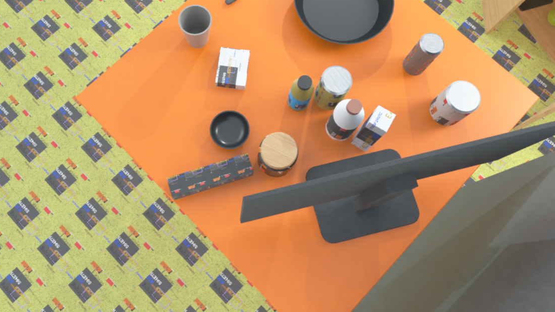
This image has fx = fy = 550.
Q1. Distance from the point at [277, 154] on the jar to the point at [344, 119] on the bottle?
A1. I'd say 155mm.

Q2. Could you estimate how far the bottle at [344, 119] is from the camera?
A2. The bottle at [344, 119] sits about 1128mm away.

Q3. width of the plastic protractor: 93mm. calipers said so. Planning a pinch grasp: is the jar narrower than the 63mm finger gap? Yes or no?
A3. no

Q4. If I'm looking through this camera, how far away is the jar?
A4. About 1146mm from the camera.

